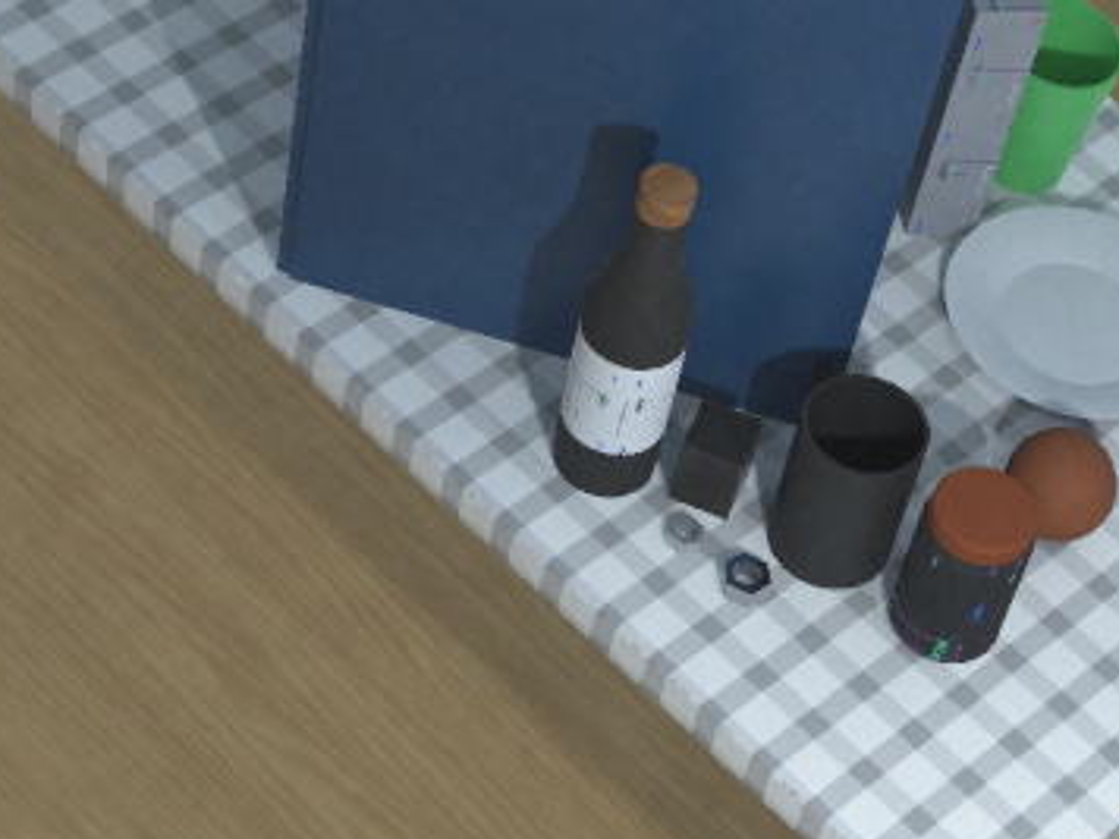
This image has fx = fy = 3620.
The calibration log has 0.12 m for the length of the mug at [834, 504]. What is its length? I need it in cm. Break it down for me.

Actual span ≈ 12.0 cm (as stated)
Answer: 12.0 cm
